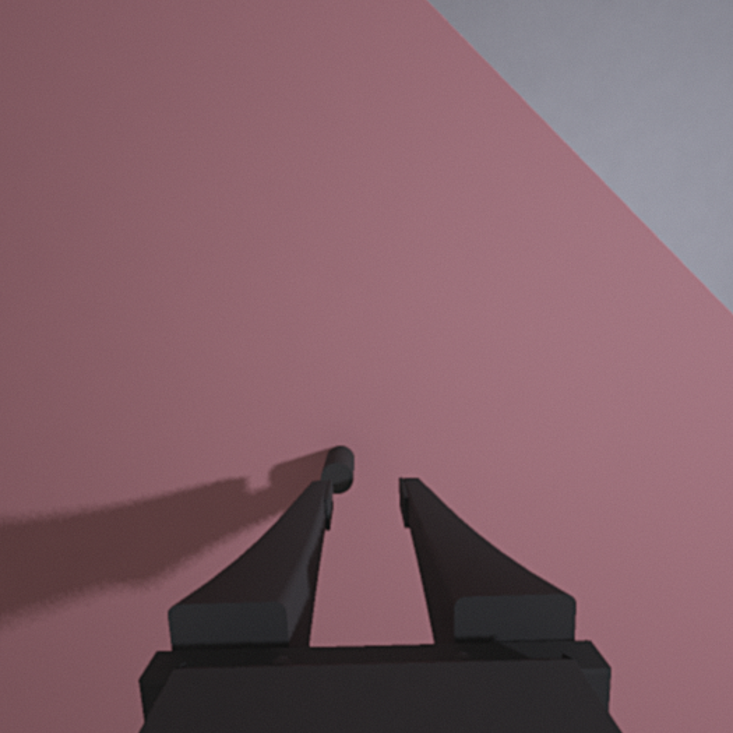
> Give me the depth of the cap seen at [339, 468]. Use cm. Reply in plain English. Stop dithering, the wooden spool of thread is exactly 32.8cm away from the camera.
The cap seen at [339, 468] sits 14.8cm from the camera.
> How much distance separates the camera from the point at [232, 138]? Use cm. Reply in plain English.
The point at [232, 138] has a depth from the camera of 15cm.
